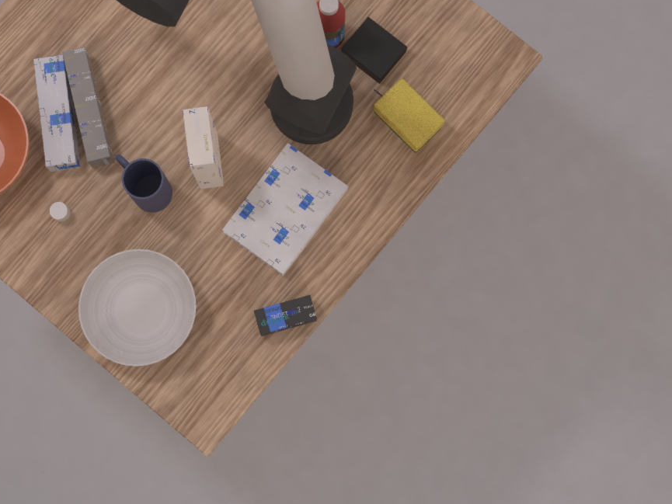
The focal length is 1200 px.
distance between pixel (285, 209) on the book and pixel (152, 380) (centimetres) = 35
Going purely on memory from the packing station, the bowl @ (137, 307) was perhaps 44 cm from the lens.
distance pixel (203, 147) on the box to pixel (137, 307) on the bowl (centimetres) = 30
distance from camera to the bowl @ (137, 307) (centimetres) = 194
